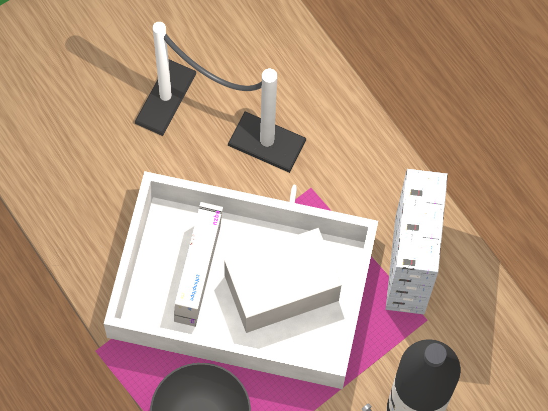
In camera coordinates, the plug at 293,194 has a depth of 283 cm.
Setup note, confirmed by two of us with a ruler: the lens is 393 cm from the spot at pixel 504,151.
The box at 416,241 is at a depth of 277 cm.
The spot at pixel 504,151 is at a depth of 393 cm.
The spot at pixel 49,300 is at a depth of 378 cm.
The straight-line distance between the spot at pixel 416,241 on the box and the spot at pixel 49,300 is 125 cm.
